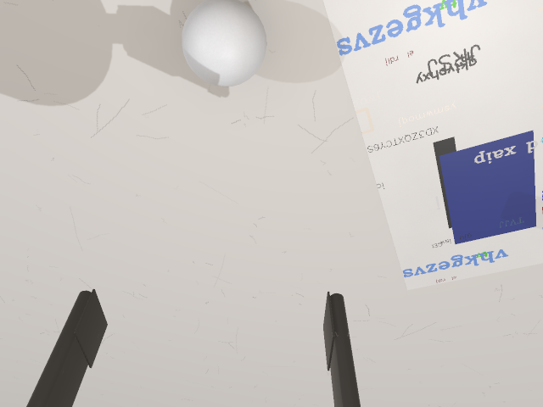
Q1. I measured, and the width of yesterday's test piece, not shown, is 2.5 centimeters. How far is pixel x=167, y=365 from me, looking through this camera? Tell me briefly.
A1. 40.9 centimeters.

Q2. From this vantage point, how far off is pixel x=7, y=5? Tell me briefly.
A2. Depth: 21.8 centimeters.

